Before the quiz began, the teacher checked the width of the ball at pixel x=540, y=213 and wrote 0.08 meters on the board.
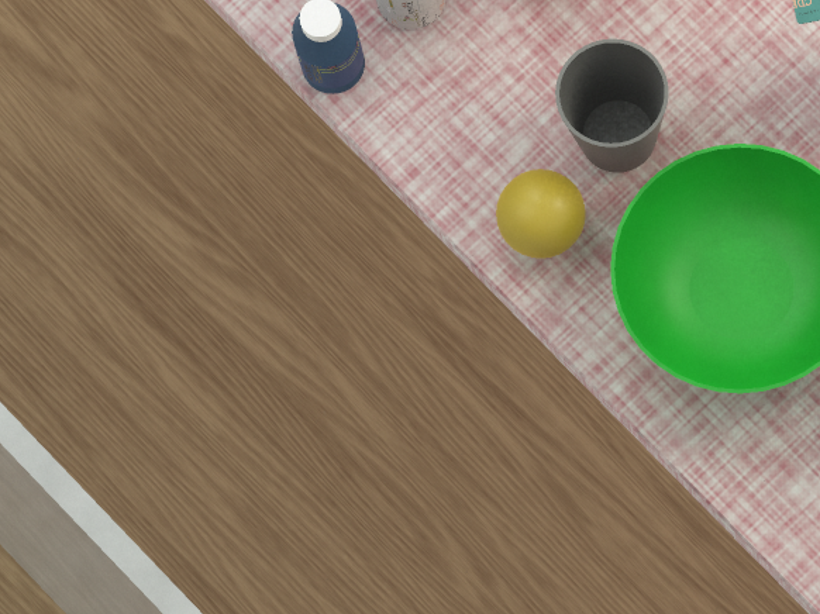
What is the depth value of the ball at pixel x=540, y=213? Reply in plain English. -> 5.67 meters.
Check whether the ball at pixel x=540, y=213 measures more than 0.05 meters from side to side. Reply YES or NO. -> YES
